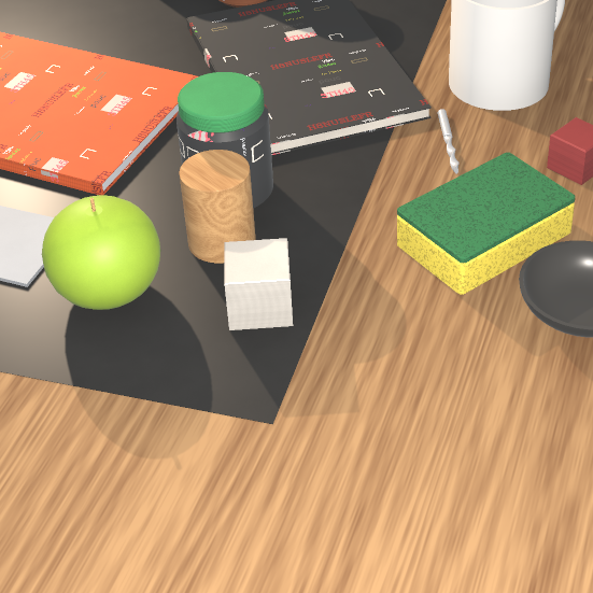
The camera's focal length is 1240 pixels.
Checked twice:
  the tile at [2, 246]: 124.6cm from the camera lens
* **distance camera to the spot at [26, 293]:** 120cm
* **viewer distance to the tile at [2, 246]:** 124.6cm
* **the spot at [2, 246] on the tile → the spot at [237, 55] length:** 39.7cm
